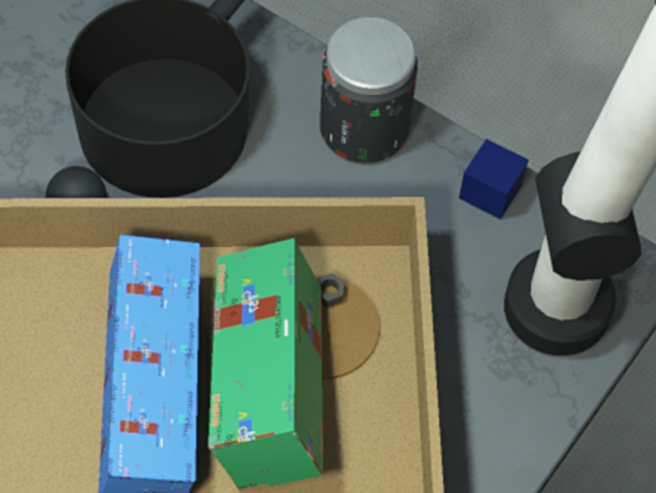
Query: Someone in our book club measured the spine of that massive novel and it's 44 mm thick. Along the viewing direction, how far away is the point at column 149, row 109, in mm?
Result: 1551 mm
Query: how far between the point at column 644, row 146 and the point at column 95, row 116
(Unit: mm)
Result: 593 mm
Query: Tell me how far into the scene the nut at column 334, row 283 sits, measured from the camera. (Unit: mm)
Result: 1447 mm
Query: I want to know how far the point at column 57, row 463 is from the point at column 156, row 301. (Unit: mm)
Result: 163 mm
